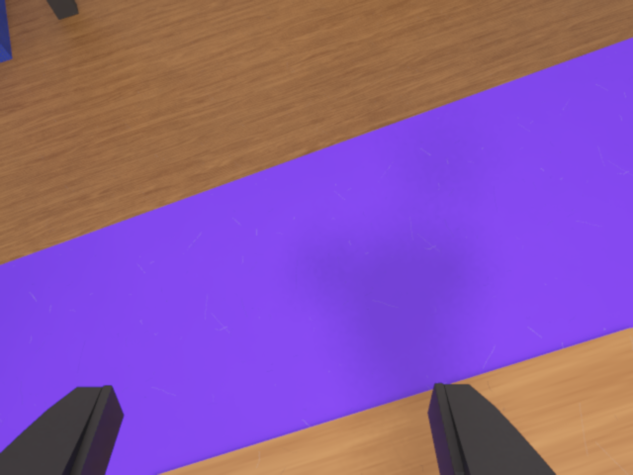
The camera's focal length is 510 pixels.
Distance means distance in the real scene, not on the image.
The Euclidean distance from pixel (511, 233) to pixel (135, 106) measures 151.6 cm.
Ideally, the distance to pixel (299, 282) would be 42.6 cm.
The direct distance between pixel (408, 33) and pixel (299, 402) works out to 159.8 cm.
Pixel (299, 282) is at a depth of 43.3 cm.
